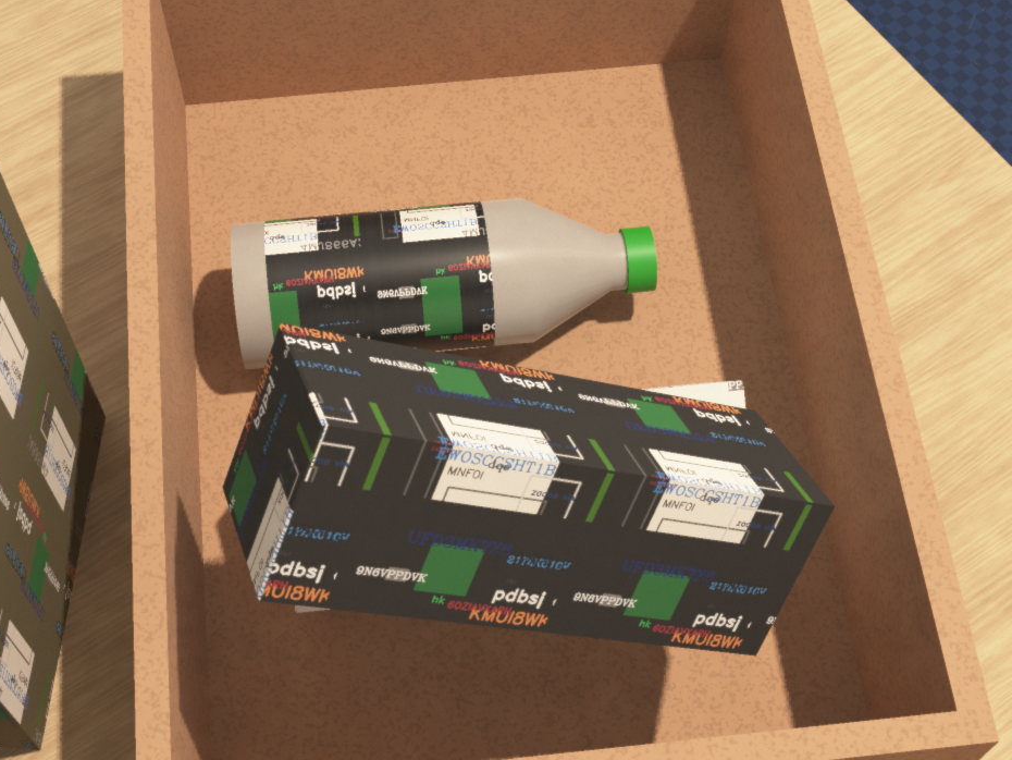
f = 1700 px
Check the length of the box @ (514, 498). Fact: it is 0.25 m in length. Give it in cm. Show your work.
Physical size = 25.0 cm (your figure)
No estimate is needed, so the answer is 25.0 cm.
